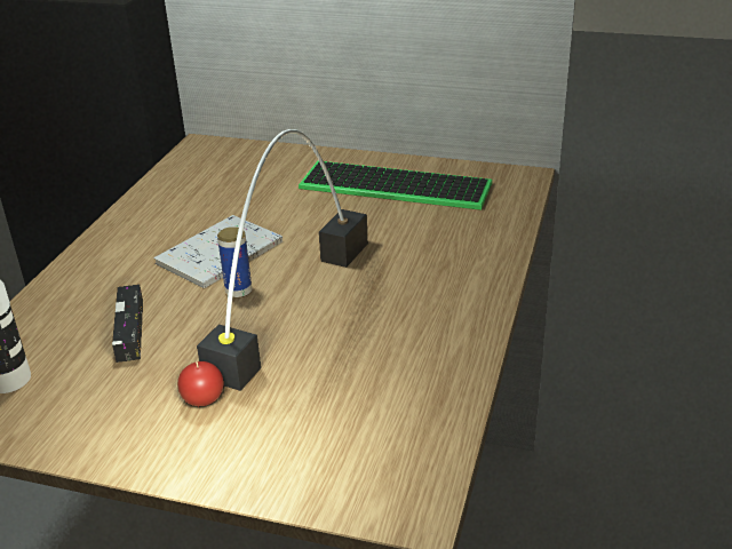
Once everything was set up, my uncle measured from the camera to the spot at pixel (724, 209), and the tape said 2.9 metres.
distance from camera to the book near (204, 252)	1.43 metres
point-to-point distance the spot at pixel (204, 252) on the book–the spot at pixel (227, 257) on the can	0.14 metres
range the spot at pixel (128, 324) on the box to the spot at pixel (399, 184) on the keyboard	0.57 metres
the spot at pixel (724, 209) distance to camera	2.9 metres
